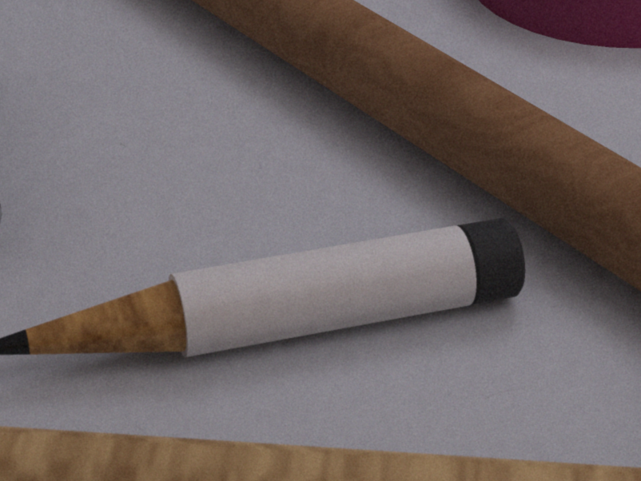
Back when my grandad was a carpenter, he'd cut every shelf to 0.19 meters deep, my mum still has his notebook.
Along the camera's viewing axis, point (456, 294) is 0.406 meters out.
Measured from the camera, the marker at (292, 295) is 0.394 meters away.
